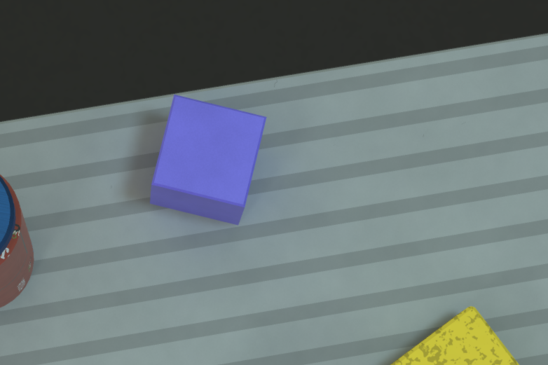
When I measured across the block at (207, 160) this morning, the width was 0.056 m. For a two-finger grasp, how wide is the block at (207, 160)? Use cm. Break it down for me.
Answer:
True size: about 5.6 cm (your figure)
There's nothing to calculate: the width is 5.6 cm.
